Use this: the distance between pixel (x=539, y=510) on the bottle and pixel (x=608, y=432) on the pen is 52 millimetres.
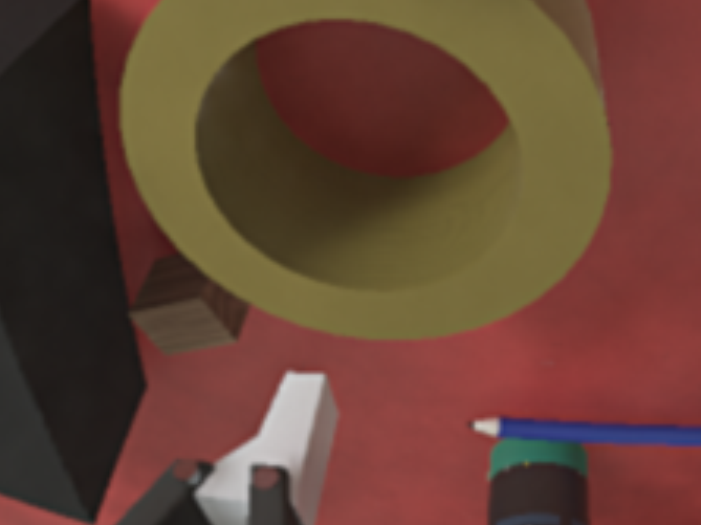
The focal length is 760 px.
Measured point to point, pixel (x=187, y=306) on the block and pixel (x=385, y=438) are 149 millimetres apart.
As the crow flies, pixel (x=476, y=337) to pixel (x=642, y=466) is 140 millimetres.
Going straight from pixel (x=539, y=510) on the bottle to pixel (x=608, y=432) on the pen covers 52 millimetres.
